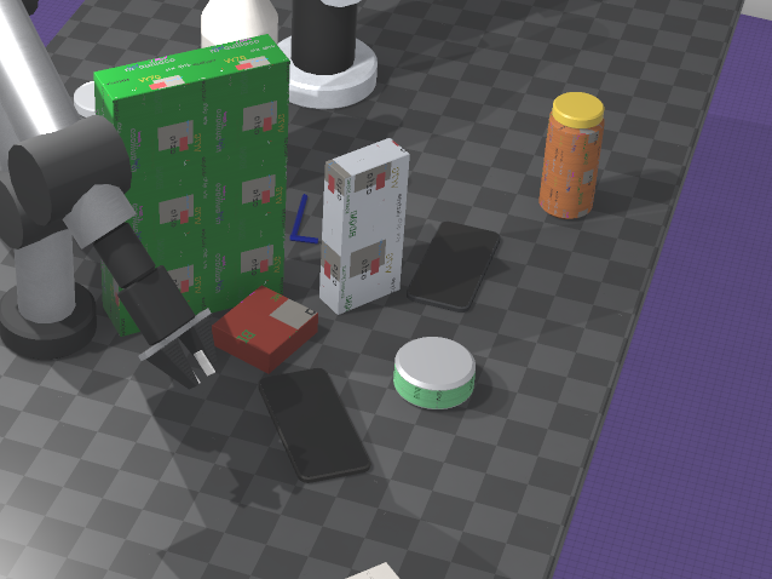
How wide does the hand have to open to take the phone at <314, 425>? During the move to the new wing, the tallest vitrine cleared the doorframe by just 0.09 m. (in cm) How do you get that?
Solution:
Depth: about 208.0 cm
Opposite edges: (280, 439), (345, 411)
Size in pixels = sqrt((345 - 280)^2 + (439 - 411)^2) = 71 px
Focal length: about 2010 px
True size = depth * size in pixels / focal length = 208.0 * 71 / 2010 = 7.3 cm
